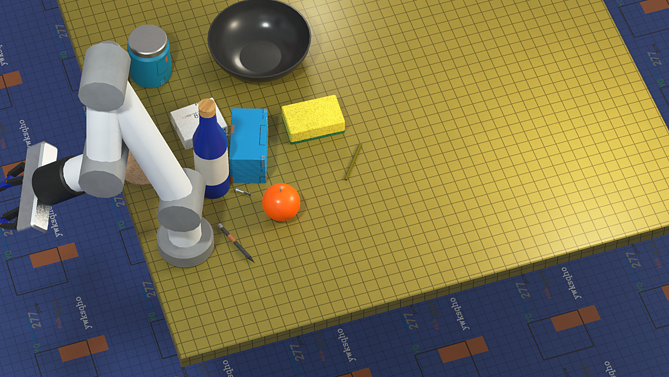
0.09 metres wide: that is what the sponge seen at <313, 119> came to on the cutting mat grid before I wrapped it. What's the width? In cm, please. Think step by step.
Actual size ≈ 9.0 cm (given)
So the width is 9.0 cm.
